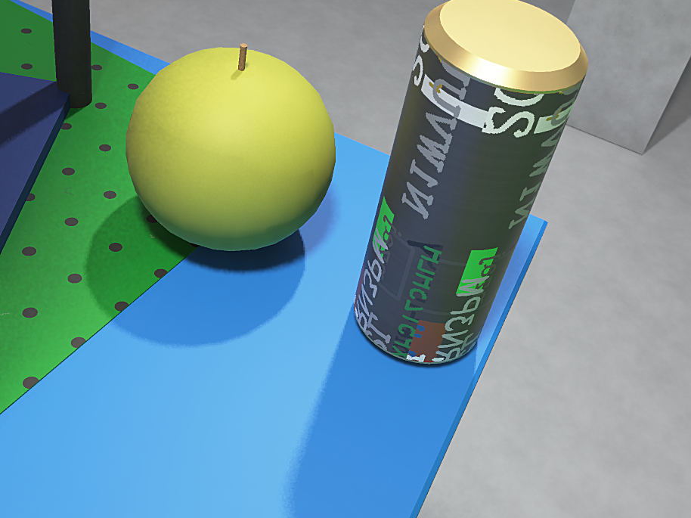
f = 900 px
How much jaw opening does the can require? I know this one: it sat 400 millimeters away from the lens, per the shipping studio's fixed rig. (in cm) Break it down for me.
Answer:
Distance from the camera ≈ 40.0 cm (from the question)
Edges: (388, 161), (534, 198)
Apparent size = √((534 - 388)² + (198 - 161)²) = 151 px
Actual size = distance from the camera · apparent size / focal length = 40.0 · 151 / 900 = 6.7 cm
